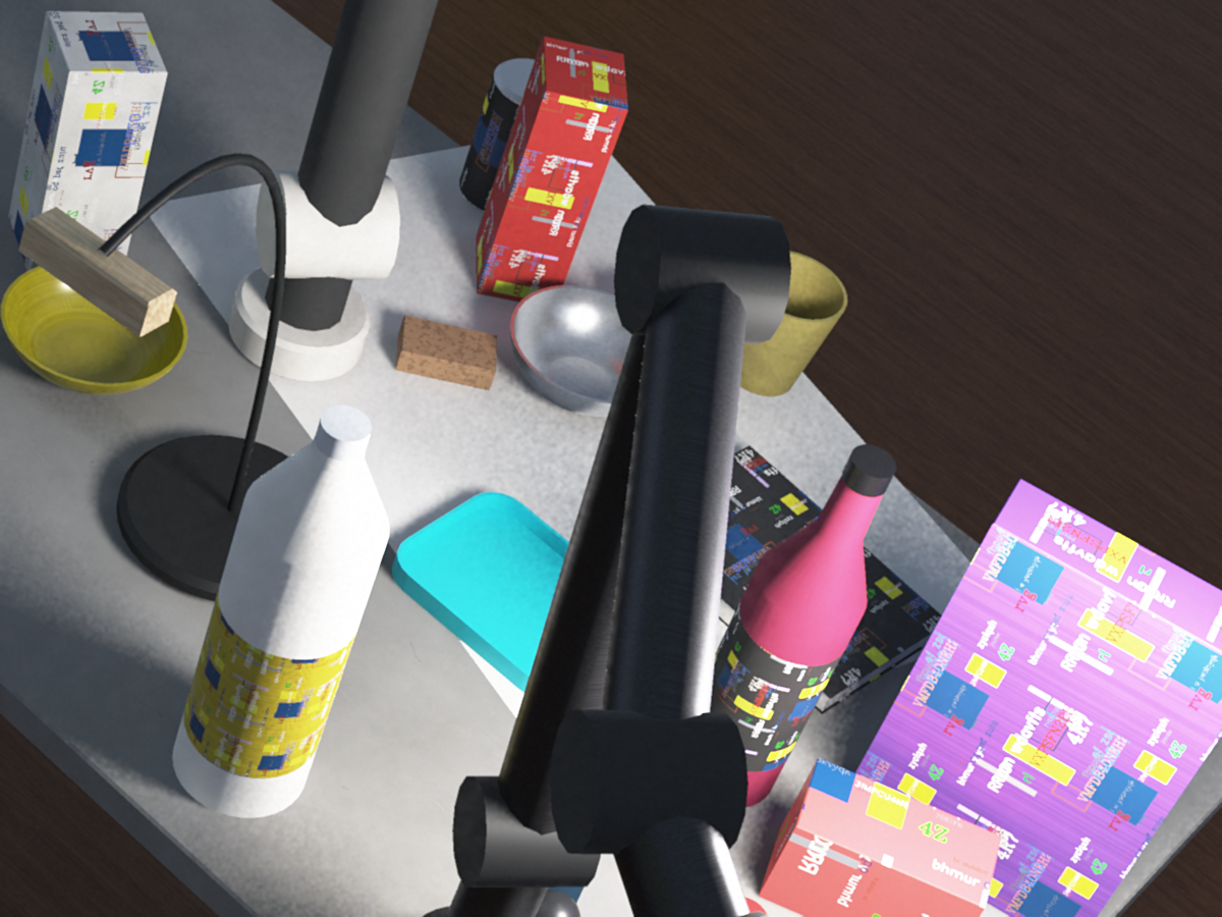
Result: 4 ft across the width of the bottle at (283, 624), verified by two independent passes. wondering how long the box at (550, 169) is Roughly 0.7 ft
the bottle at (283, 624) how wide I think there's been a mix-up: it looks like 0.3 ft, not 4 ft.
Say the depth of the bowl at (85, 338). Roughly 6.5 ft
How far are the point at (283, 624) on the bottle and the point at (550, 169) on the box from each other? Roughly 2 ft
